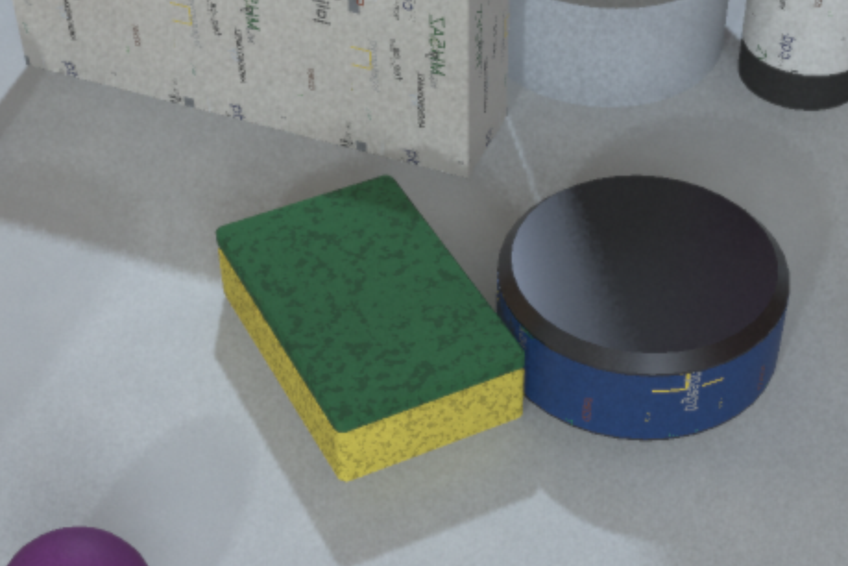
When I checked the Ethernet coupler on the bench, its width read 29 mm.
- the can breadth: 82 mm
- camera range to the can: 498 mm
